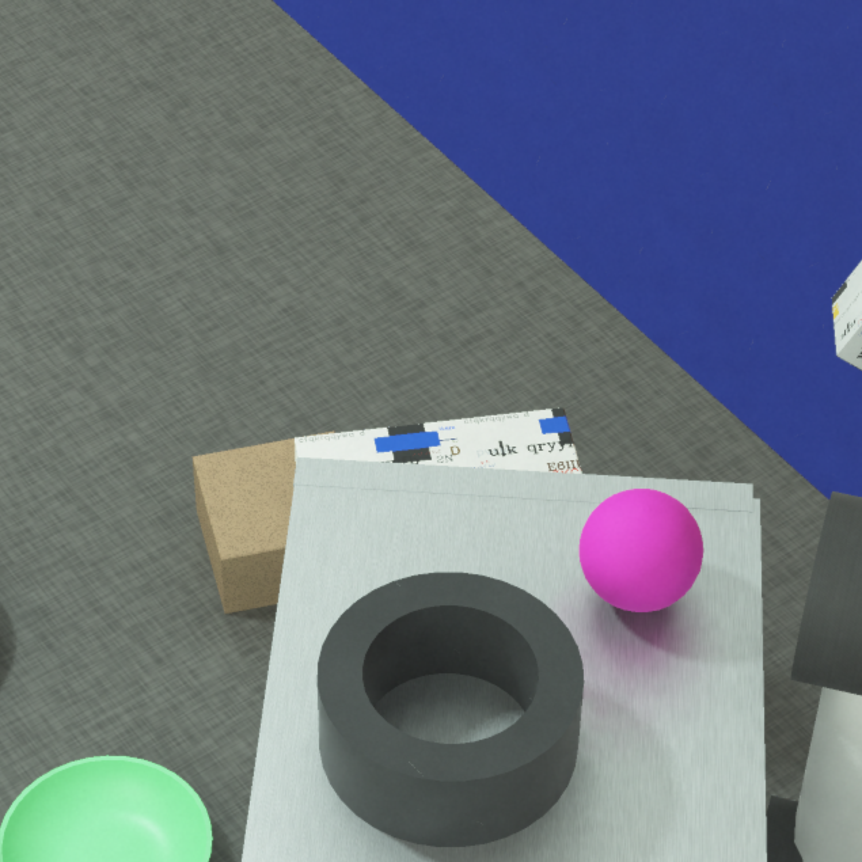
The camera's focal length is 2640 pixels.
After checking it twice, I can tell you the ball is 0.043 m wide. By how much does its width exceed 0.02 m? 0.023 m.
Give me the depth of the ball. Approx. 0.913 m.
